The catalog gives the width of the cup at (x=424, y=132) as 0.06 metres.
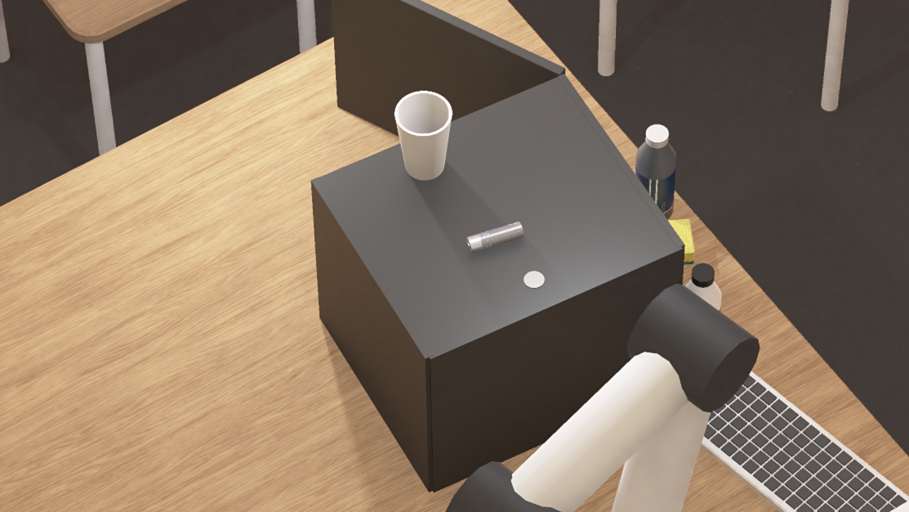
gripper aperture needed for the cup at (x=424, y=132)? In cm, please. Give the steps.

Real size = 6.0 cm (given)
No estimate is needed, so the answer is 6.0 cm.
